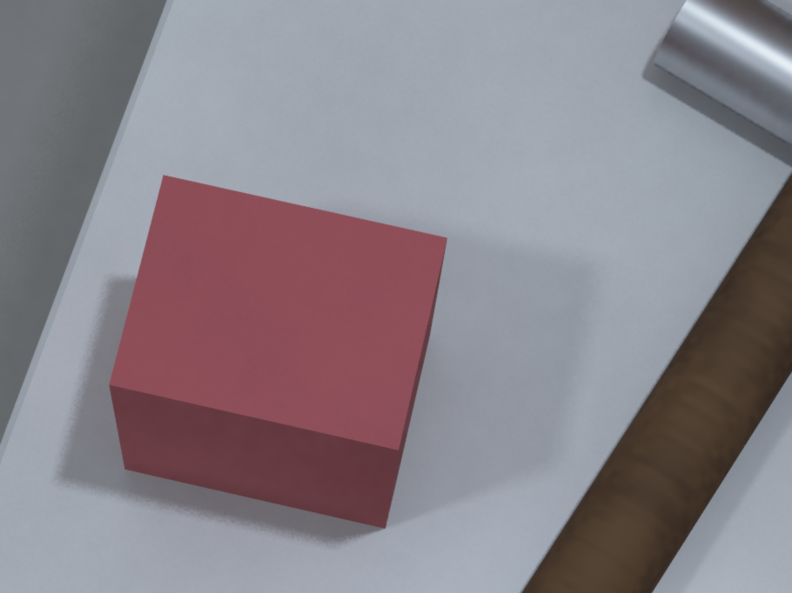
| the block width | 64mm |
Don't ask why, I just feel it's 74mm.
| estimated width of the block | 64mm |
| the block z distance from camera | 644mm |
